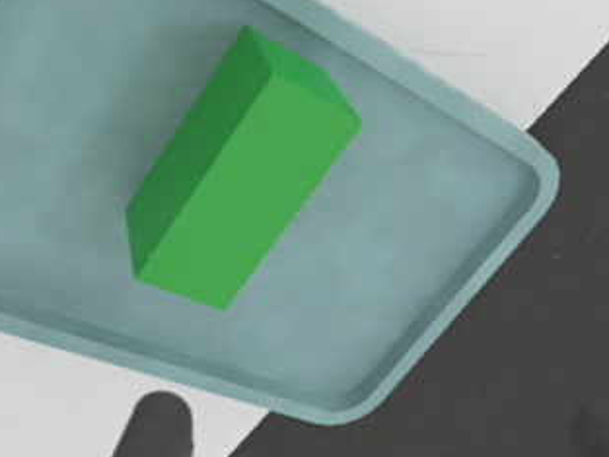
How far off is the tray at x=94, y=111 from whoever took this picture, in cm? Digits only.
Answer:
25
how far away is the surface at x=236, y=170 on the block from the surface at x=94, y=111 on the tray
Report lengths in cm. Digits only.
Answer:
6
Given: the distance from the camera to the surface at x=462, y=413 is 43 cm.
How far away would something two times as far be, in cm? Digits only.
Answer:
86
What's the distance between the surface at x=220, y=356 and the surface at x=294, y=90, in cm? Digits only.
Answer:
16
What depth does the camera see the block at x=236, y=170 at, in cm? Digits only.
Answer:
25
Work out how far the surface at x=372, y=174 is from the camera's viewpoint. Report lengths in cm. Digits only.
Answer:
32
